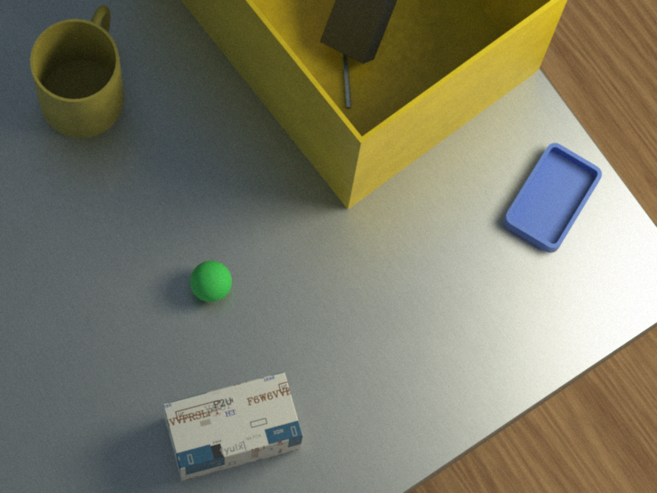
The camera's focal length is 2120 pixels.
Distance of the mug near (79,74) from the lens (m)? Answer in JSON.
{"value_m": 2.25}

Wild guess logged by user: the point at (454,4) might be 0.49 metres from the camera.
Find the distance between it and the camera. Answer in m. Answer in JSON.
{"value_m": 2.29}

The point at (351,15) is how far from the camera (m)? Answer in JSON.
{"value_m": 2.22}

